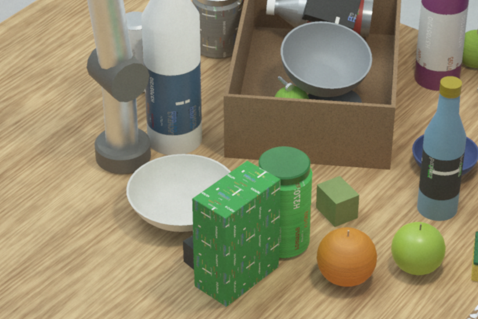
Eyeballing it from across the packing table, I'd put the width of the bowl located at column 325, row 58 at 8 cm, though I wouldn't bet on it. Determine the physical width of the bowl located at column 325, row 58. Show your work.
Depth: about 228.2 cm
Endpoints: (281, 59), (371, 59)
Size in the image = 371 - 281 = 90 px
Focal length: about 1410 px
Physical size = depth * size in the image / focal length = 228.2 * 90 / 1410 = 14.6 cm
